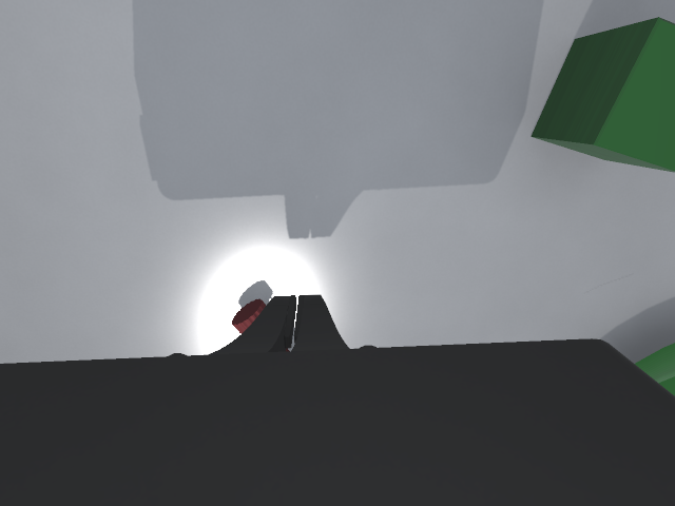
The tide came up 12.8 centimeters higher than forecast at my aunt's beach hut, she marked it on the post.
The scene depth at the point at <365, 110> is 12.1 centimeters.
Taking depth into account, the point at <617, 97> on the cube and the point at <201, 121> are 12.2 centimeters apart.
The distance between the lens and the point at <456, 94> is 12.1 centimeters.
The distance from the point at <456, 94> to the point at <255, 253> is 9.2 centimeters.
